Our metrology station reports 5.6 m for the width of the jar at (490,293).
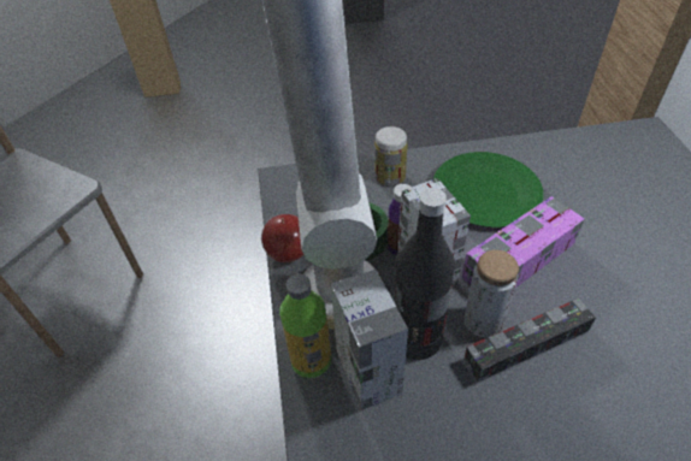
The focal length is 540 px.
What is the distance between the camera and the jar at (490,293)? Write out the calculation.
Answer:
5.6 m can't be right, so I'll go by the picture.
True span ≈ 5.6 cm
Endpoints: (470, 288), (510, 298)
Span in the image = √((510 − 470)² + (298 − 288)²) = 41 px
Depth = focal length × true span ÷ span in the image = 540 × 5.6 ÷ 41 = 73.8 cm
